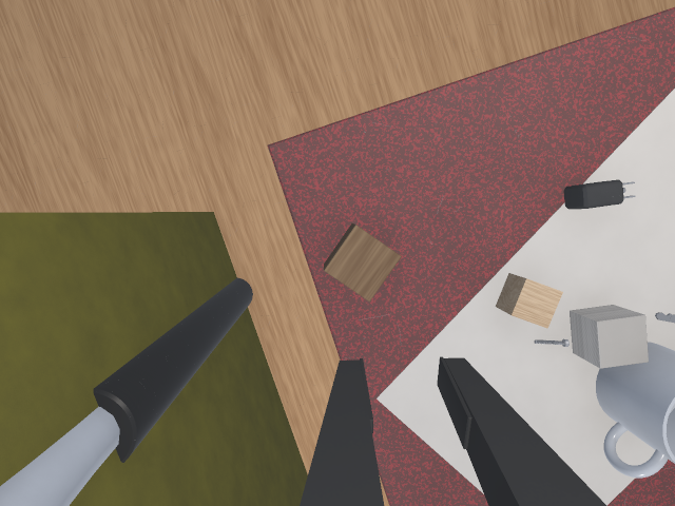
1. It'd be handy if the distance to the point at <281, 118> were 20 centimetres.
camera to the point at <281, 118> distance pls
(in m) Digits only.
1.076
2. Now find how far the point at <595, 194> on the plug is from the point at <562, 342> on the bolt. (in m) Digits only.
0.151
